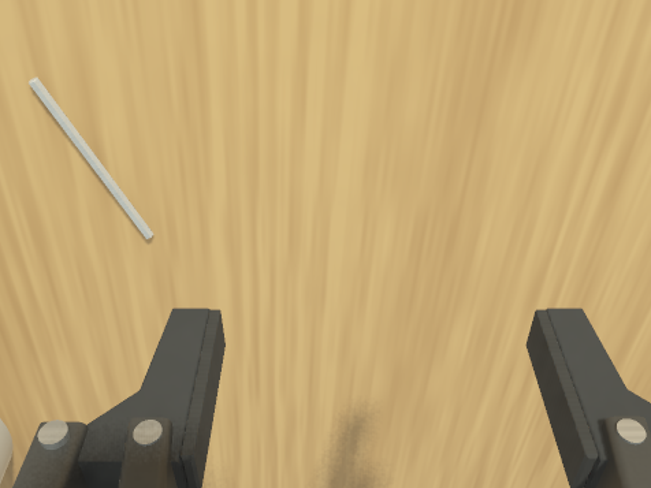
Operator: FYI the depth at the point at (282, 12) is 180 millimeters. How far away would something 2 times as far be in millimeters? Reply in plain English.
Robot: Going by the figure you gave, it's 360 millimeters.
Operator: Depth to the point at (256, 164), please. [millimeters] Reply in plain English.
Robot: Depth: 212 millimeters.
